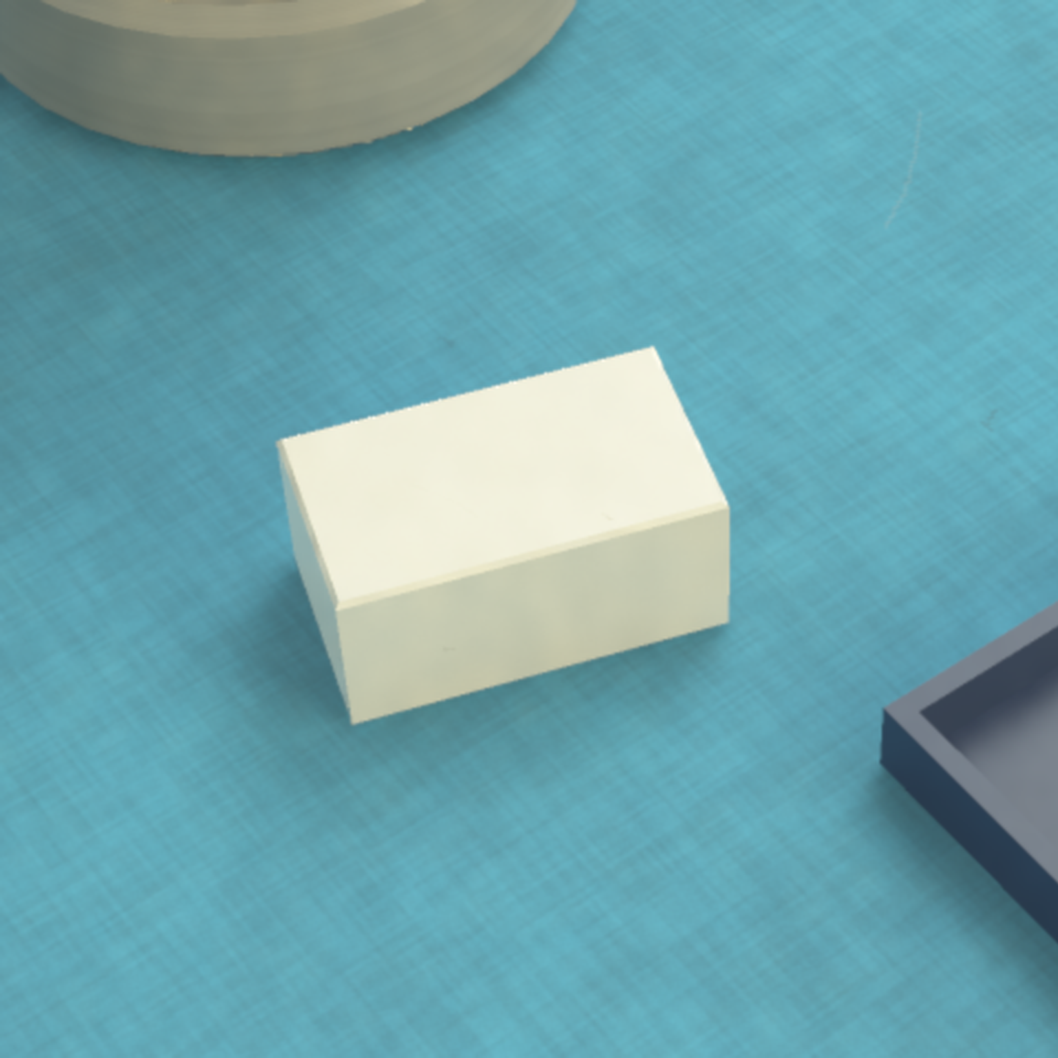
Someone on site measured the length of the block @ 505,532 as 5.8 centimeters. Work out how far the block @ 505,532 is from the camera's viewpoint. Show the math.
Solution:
Physical size = 5.8 cm (given)
Opposite edges: (305, 585), (714, 476)
Apparent size = √((714 - 305)² + (585 - 476)²) = 423 px
Focal length ≈ 3060 px
Distance = focal length × physical size / apparent size = 3060 × 5.8 / 423 = 42.0 cm
